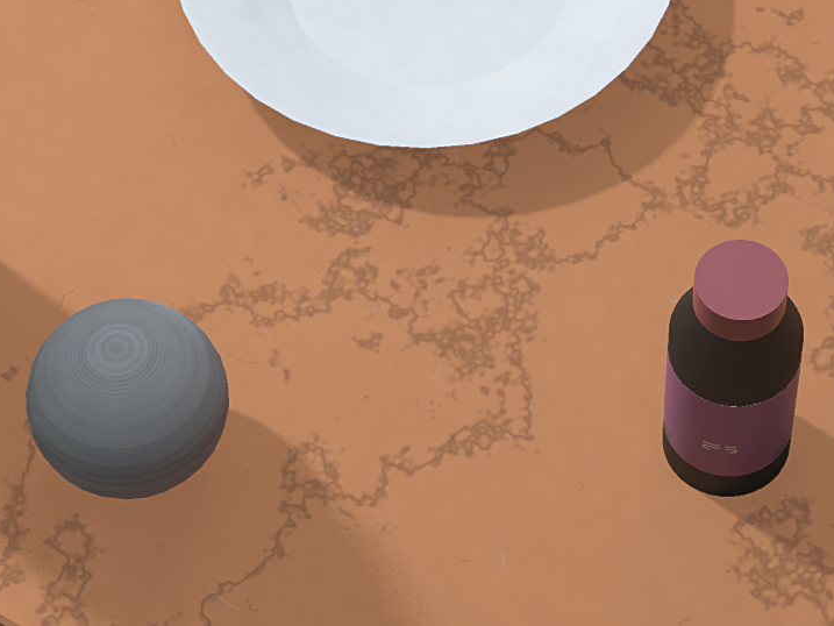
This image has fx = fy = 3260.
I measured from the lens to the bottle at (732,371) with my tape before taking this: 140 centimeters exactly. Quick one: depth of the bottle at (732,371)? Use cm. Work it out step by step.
Depth ≈ 140.0 cm (given)
So the depth is 140.0 cm.
